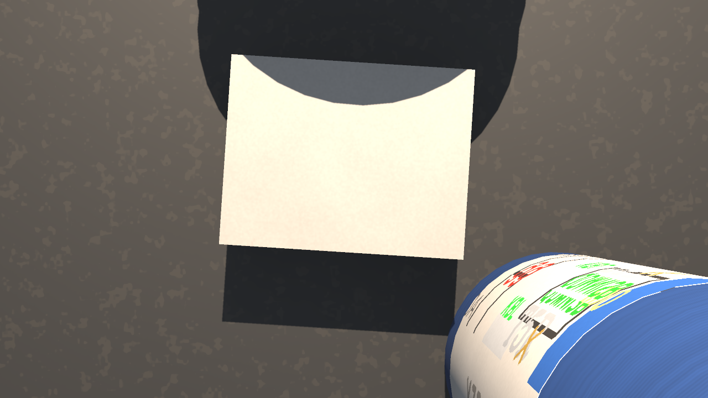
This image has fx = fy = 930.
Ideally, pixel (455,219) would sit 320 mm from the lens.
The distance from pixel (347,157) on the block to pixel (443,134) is 24 mm.
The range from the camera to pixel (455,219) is 227 mm.
